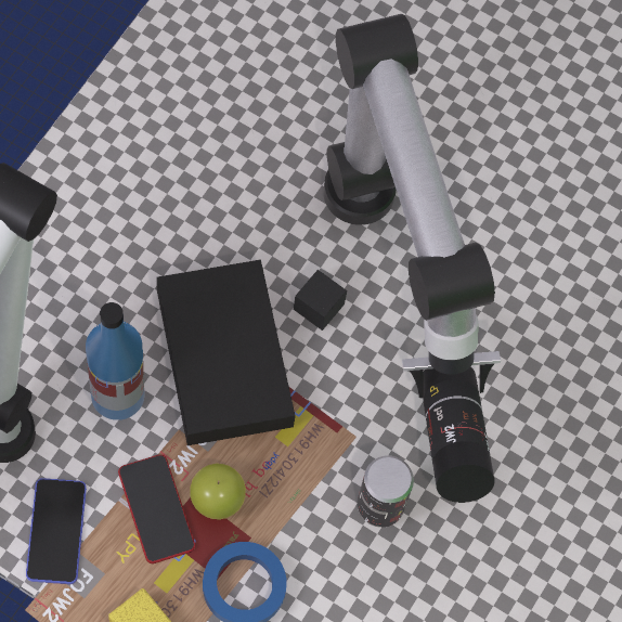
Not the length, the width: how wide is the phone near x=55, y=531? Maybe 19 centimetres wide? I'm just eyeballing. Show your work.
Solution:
Distance ≈ 270.2 cm
Endpoints: (31, 528), (82, 533)
Size in the image = √((82 − 31)² + (533 − 528)²) = 51 px
Focal length ≈ 1970 px
Actual size = distance × size in the image / focal length = 270.2 × 51 / 1970 = 7.0 cm
